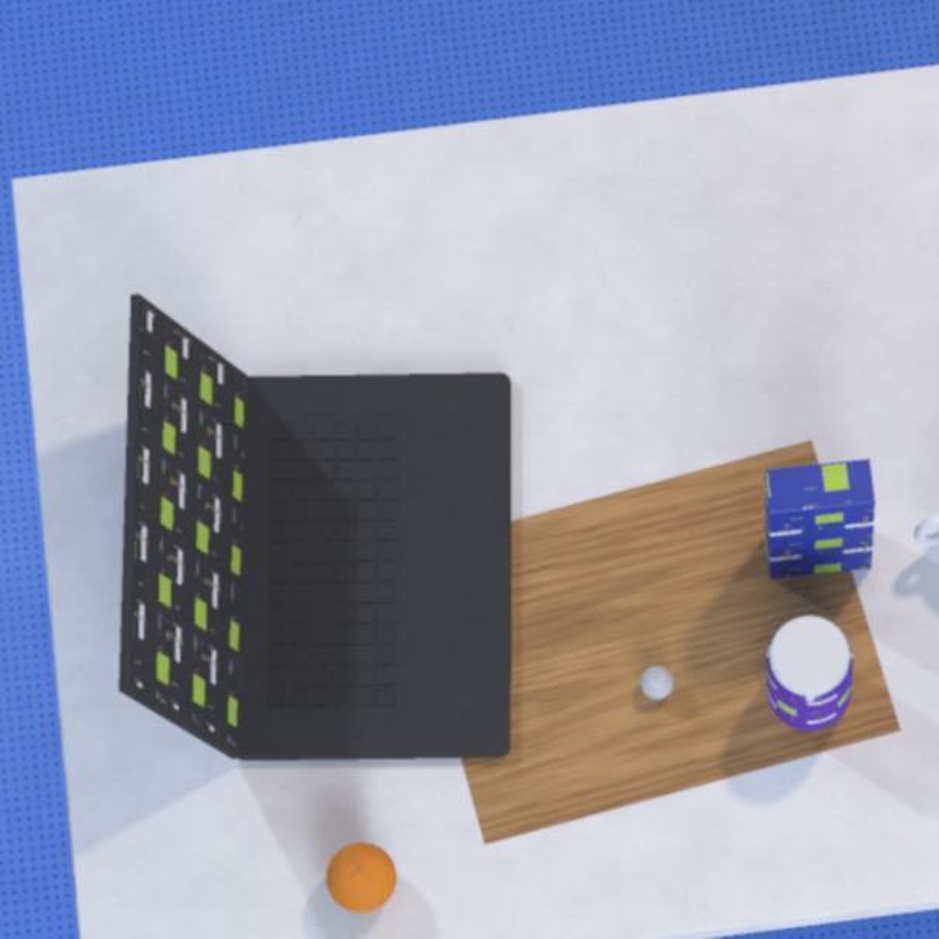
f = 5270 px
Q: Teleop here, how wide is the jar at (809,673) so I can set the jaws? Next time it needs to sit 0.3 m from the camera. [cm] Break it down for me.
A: Depth ≈ 448.5 cm
Edge pixels: (767, 673), (851, 673)
Size in pixels = 851 - 767 = 84 px
Physical size = depth · size in pixels / focal length = 448.5 · 84 / 5270 = 7.1 cm
